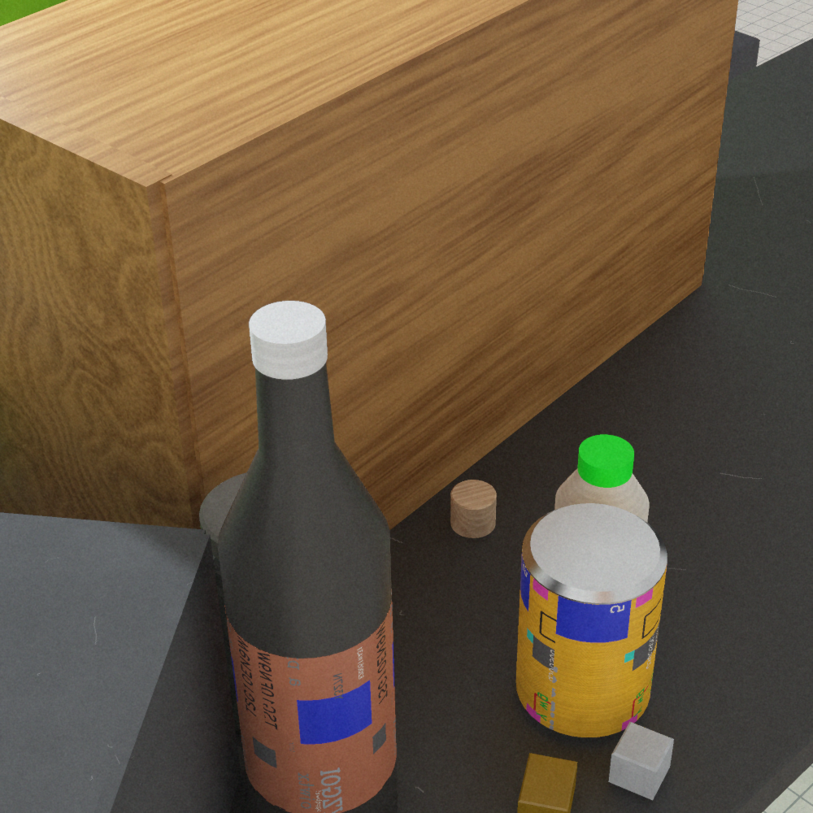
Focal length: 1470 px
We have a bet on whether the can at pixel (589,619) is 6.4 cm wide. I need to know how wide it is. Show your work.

Distance ≈ 76.2 cm
Endpoints: (518, 614), (658, 627)
Apparent size = sqrt((658 - 518)^2 + (627 - 614)^2) = 141 px
True size = distance * apparent size / focal length = 76.2 * 141 / 1470 = 7.3 cm
